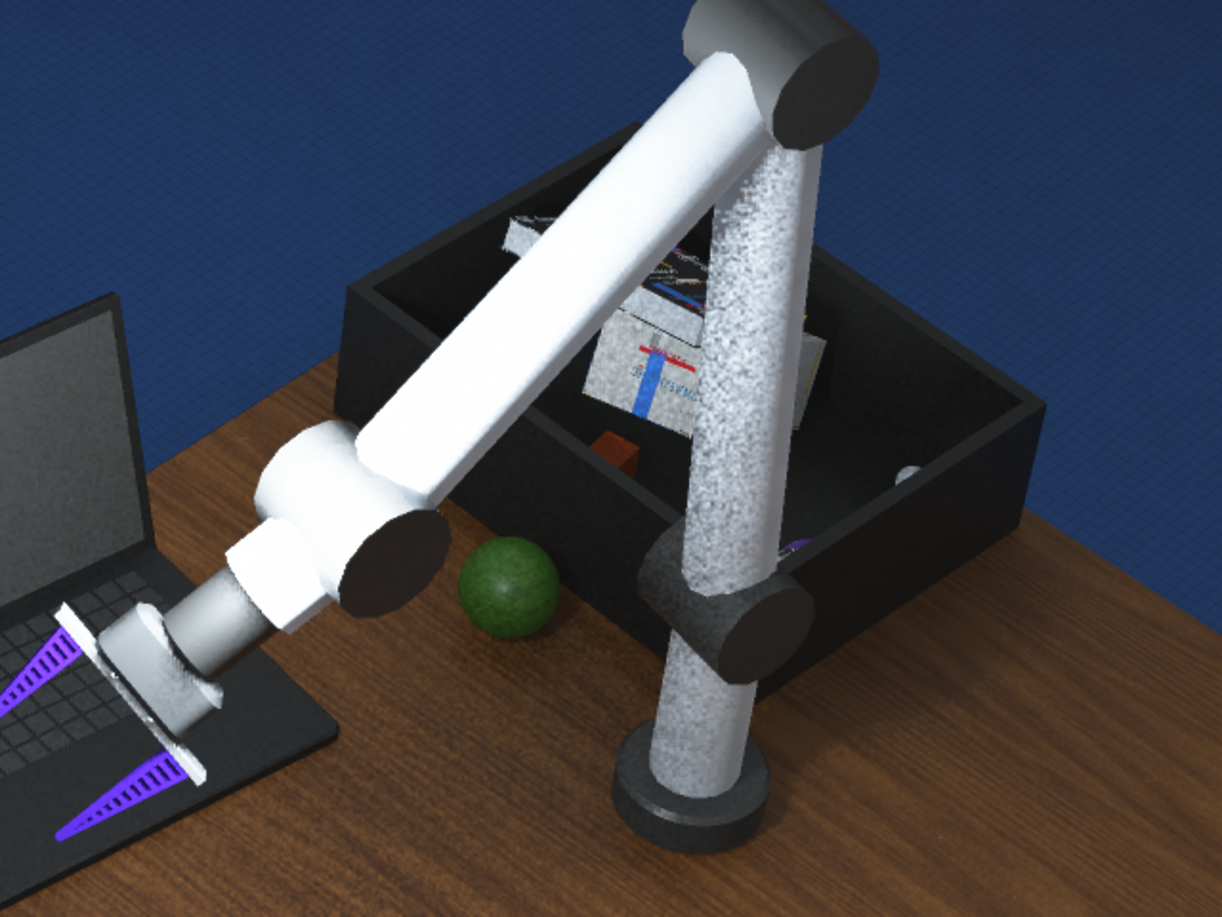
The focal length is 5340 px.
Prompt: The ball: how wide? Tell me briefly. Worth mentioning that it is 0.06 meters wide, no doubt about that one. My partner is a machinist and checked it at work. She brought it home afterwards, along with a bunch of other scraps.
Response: 0.06 meters wide.

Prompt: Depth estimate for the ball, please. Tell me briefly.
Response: 3.21 meters.

